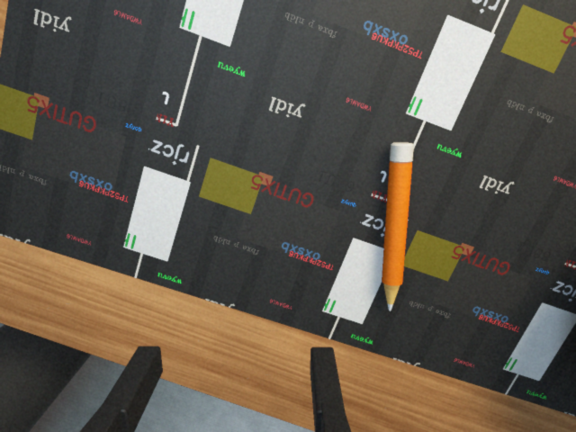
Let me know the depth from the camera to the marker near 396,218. approximately 25 cm
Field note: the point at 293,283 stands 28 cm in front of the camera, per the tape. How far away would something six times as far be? 168 cm
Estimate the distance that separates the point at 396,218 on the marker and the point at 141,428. approximately 127.8 cm
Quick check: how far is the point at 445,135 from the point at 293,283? approximately 14.6 cm
